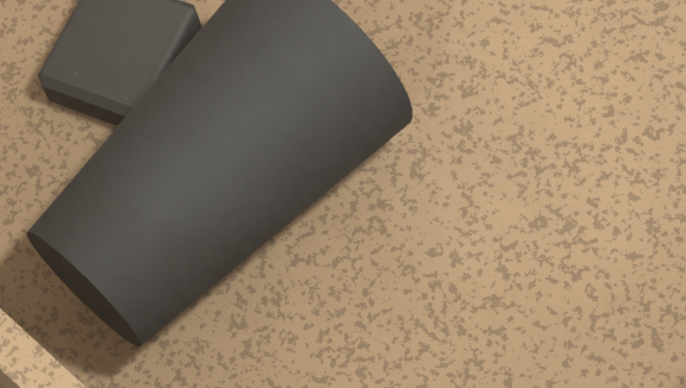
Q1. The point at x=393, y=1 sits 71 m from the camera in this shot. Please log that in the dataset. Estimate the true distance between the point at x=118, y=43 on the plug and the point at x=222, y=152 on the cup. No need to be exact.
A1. About 9 cm

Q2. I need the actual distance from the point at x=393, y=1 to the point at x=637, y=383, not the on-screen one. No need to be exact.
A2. About 16 cm

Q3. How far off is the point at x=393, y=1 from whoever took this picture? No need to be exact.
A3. It looks closer to 71 cm, so I'd double-check that 71 m.

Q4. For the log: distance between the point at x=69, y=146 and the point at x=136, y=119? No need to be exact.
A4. About 7 cm

